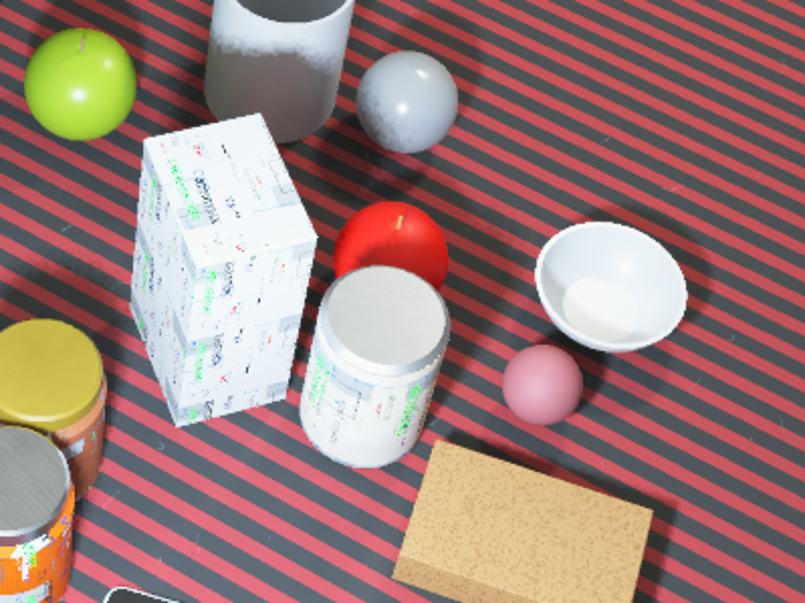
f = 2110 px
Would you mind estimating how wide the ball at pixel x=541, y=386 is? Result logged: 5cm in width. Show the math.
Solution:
Actual span ~ 5.0 cm (from the question)
No estimate is needed, so the answer is 5.0 cm.
